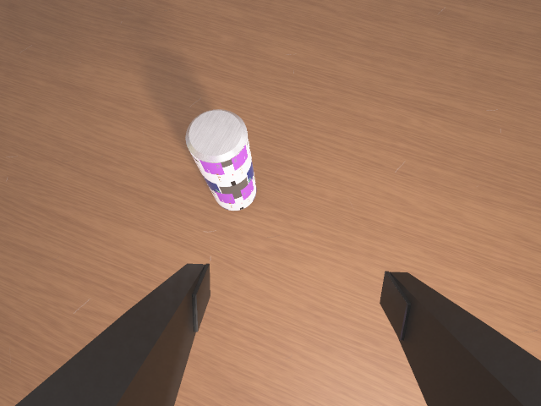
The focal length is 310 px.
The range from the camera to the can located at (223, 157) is 25.2 cm.
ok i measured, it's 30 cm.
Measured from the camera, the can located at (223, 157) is 30 cm away.
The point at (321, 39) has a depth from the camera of 55.6 cm.
